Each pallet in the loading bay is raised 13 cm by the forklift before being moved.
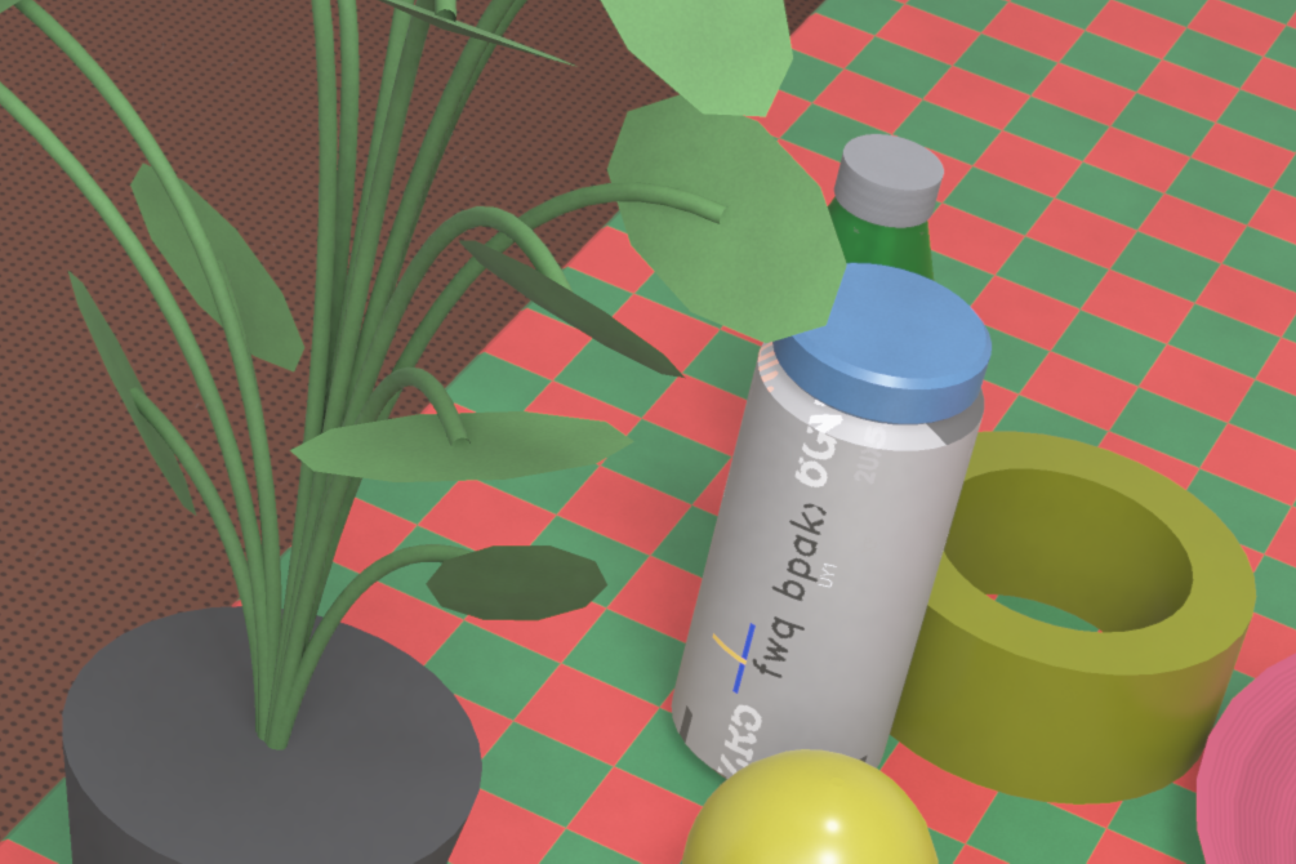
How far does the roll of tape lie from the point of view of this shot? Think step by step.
Physical size ≈ 8.9 cm
Edges: (932, 585), (1231, 673)
Size in pixels = √((1231 − 932)² + (673 − 585)²) = 312 px
Focal length ≈ 3890 px
Distance = focal length × physical size ÷ size in pixels = 3890 × 8.9 ÷ 312 = 111.0 cm
